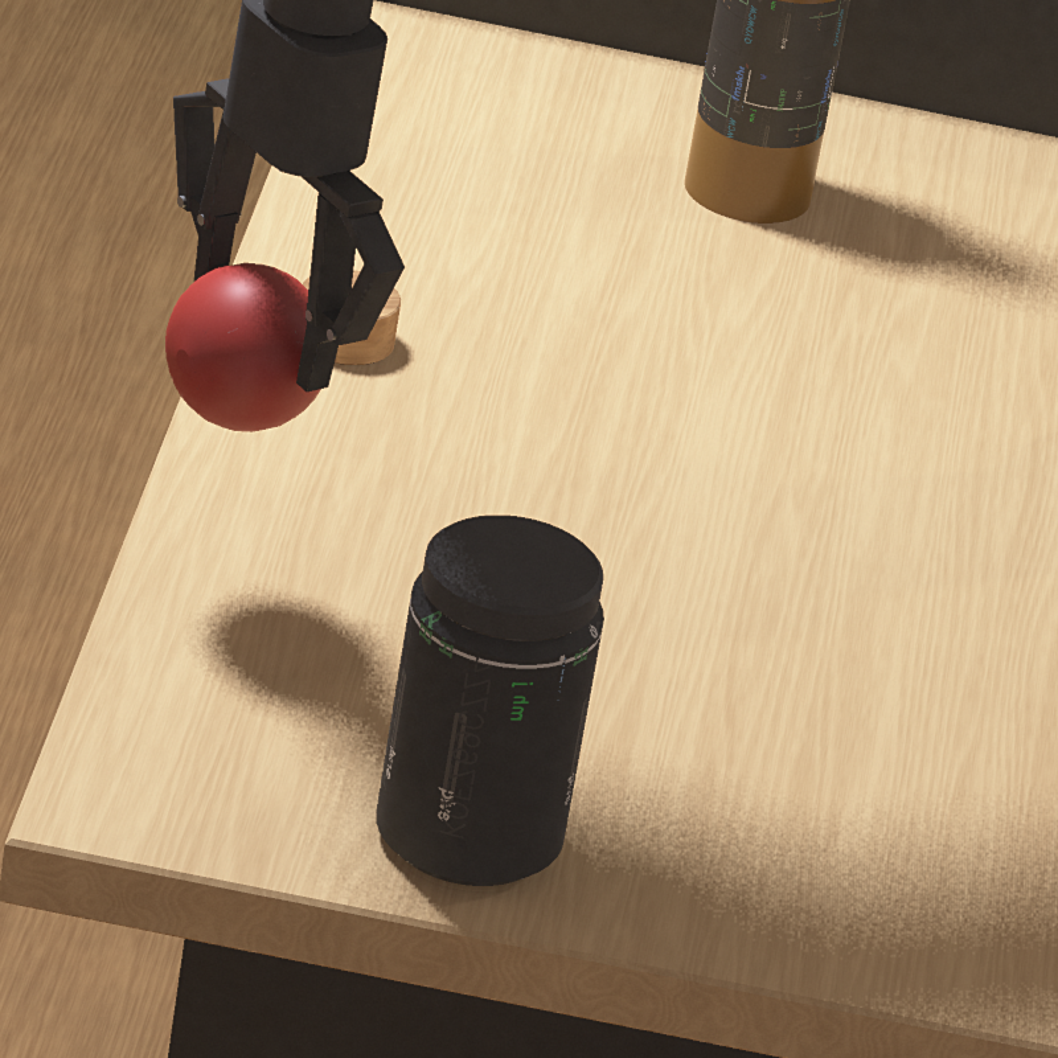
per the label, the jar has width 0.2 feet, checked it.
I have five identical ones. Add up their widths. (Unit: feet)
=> 1
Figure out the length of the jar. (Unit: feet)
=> 0.4
